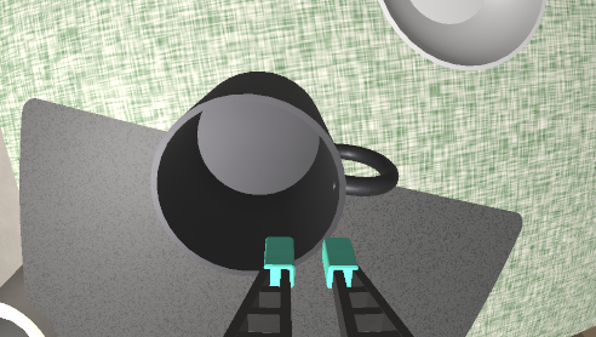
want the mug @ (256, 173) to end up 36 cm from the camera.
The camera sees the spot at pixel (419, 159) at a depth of 29 cm.
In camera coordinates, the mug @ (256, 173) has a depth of 28 cm.
